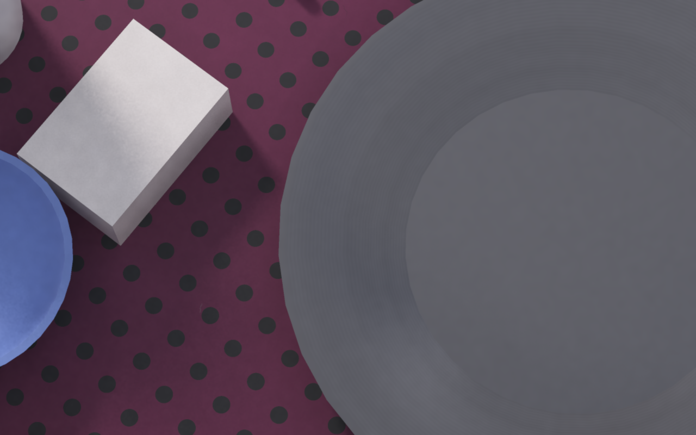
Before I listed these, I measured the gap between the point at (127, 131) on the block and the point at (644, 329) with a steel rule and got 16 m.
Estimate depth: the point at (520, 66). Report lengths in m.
0.771 m
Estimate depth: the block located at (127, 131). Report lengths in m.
0.746 m
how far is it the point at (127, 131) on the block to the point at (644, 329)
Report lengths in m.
It looks closer to 0.207 m, so I'd double-check that 16 m.
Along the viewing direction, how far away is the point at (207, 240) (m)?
0.761 m
